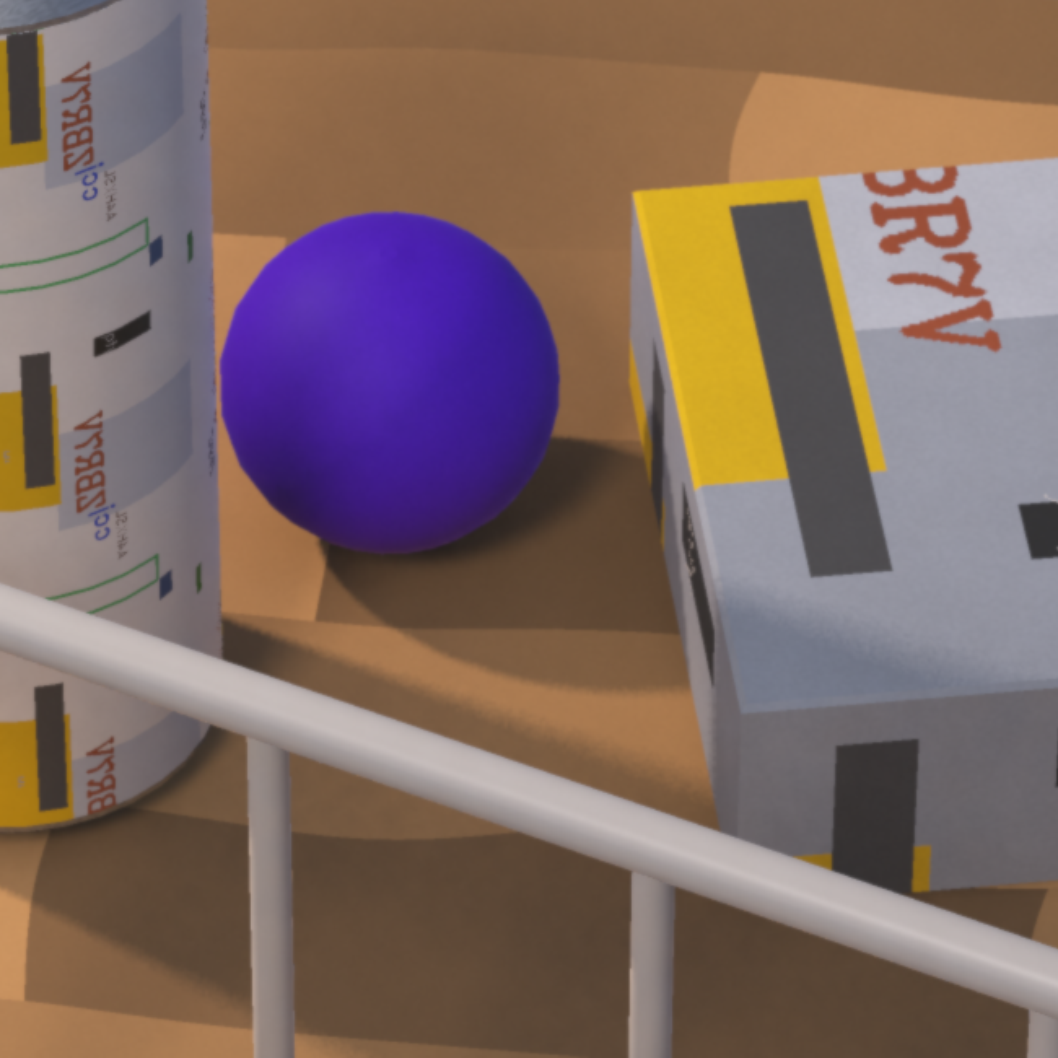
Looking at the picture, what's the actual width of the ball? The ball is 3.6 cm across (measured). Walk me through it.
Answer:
Physical size ≈ 3.6 cm, as given
So the width is 3.6 cm.
